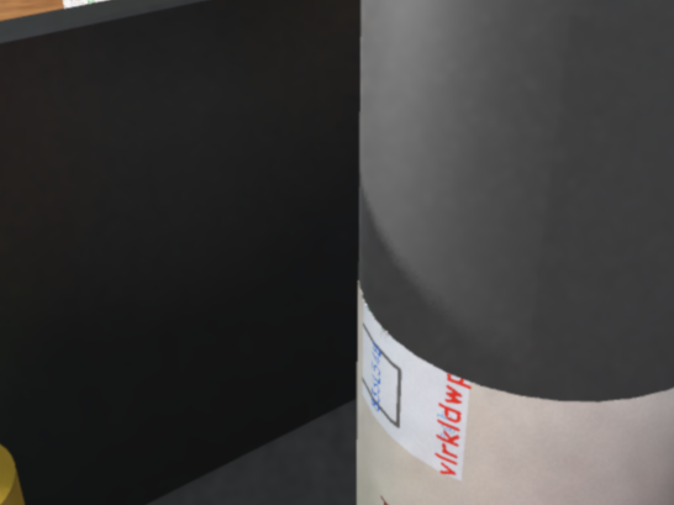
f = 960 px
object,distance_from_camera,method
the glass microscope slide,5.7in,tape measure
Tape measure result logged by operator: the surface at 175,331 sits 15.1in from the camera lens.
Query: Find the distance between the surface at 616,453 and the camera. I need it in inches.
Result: 9.5
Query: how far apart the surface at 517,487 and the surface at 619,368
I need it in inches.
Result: 1.8
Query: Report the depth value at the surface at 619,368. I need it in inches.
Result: 8.9
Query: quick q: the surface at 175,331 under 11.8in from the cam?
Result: No
